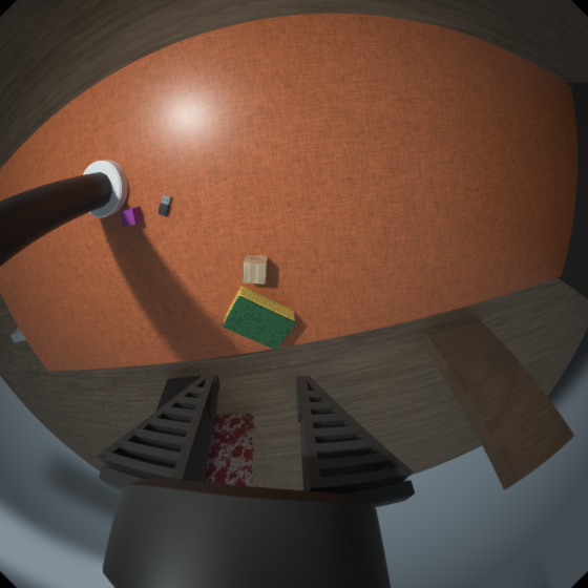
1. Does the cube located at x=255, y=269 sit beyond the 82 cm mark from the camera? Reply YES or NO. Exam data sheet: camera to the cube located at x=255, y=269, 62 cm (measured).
NO
